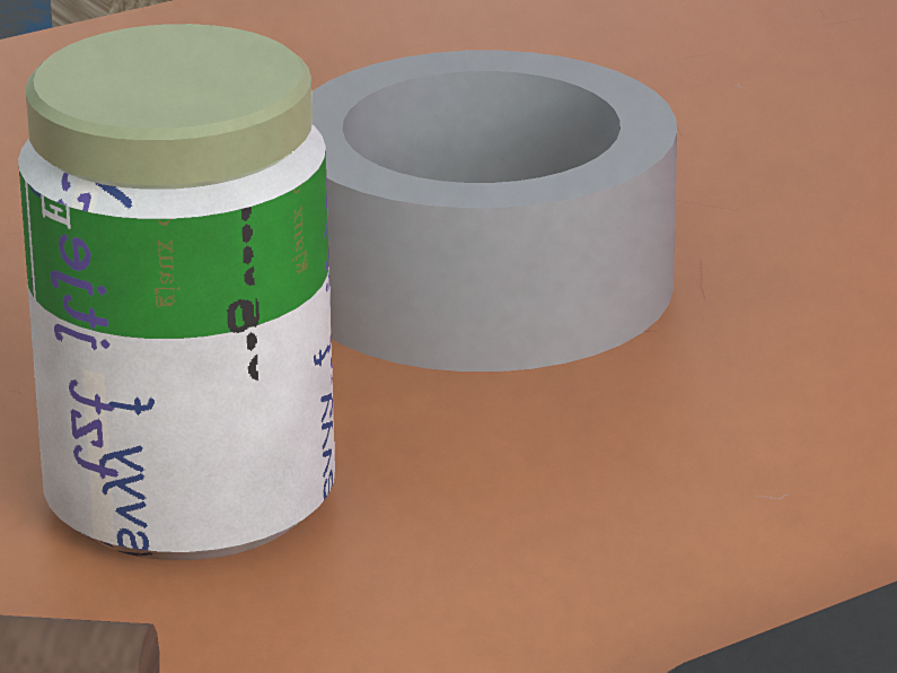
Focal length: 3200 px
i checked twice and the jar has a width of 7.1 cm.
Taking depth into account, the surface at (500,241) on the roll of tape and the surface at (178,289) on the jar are 13.1 cm apart.
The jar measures 7.1 cm across.
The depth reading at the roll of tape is 83.6 cm.
